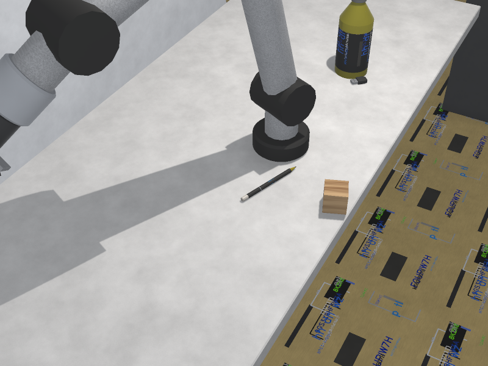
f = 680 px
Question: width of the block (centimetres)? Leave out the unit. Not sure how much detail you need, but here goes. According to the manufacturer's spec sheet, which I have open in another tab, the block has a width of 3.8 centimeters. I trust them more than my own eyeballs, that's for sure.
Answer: 3.8

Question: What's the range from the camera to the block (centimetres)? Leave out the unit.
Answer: 106

